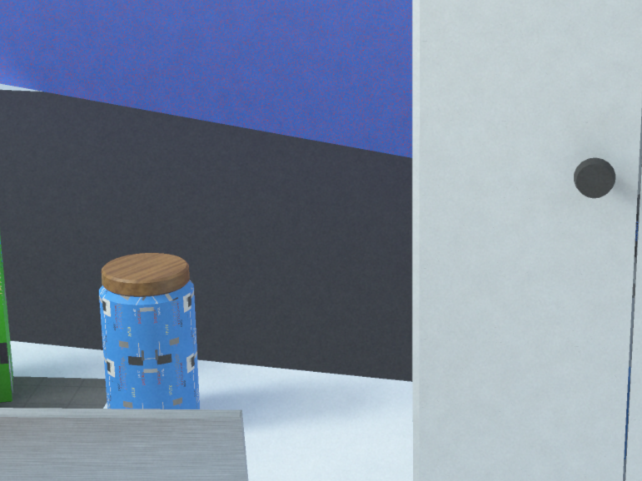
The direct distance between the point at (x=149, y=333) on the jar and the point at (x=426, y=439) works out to 27 cm.
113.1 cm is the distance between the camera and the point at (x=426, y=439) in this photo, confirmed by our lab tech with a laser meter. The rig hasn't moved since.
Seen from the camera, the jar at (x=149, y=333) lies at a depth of 126.6 cm.
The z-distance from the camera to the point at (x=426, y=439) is 113.1 cm.
